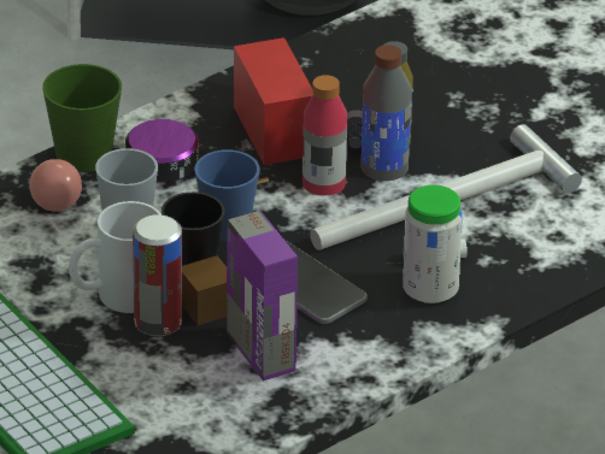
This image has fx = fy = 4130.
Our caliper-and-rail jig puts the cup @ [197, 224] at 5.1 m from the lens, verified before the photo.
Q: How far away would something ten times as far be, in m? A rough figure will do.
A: 51
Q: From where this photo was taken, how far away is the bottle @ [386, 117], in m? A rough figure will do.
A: 5.2
